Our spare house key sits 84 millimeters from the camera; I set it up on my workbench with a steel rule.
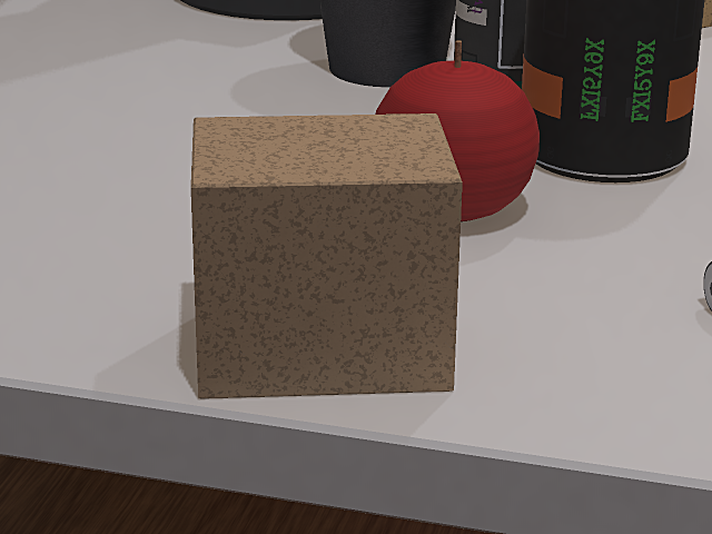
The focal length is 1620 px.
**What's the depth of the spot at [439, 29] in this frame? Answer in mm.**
About 789 millimeters.

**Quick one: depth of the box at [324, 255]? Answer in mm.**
About 493 millimeters.

